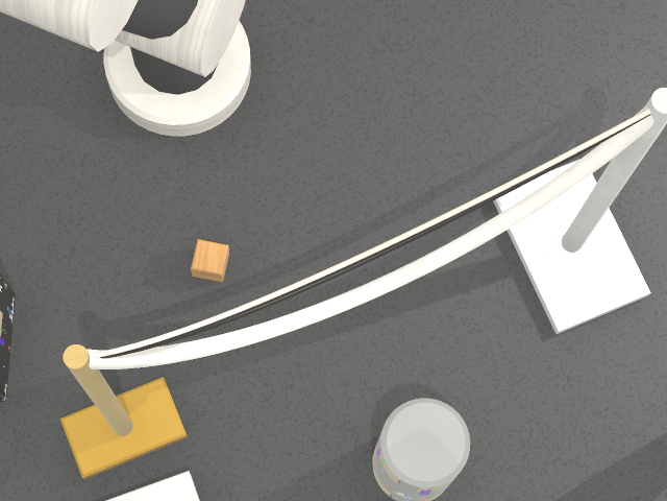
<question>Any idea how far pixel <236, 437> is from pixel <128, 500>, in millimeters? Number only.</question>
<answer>103</answer>
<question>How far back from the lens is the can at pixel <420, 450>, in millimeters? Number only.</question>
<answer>1087</answer>
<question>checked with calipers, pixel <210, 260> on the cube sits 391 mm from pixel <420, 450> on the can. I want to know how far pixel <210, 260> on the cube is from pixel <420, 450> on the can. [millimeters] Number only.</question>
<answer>391</answer>
